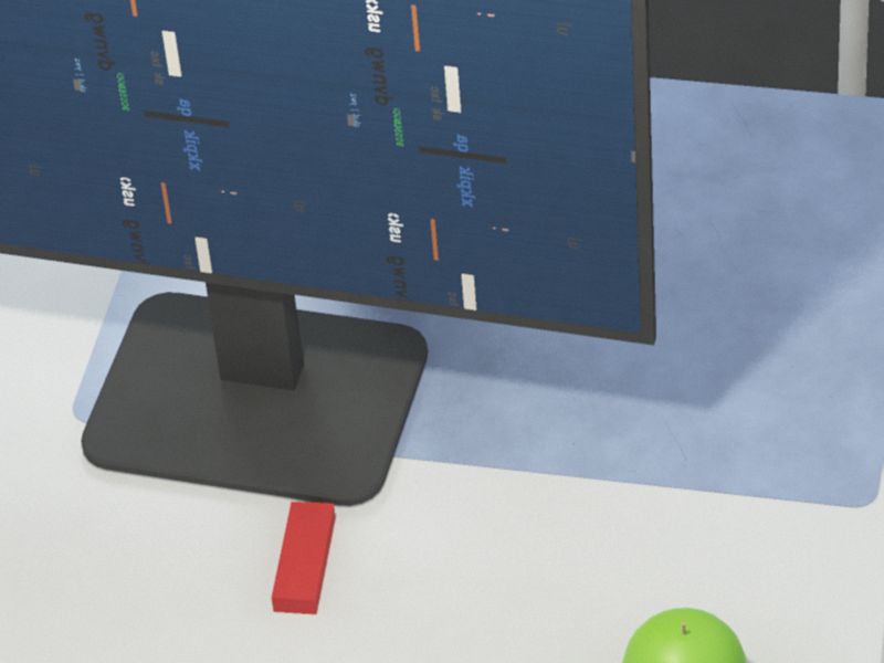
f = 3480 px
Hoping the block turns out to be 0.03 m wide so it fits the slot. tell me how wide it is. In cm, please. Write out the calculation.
Depth ≈ 235.0 cm
Edges: (280, 553), (326, 562)
Span in the image = √((326 - 280)² + (562 - 553)²) = 47 px
Physical span = depth · span in the image / focal length = 235.0 · 47 / 3480 = 3.2 cm
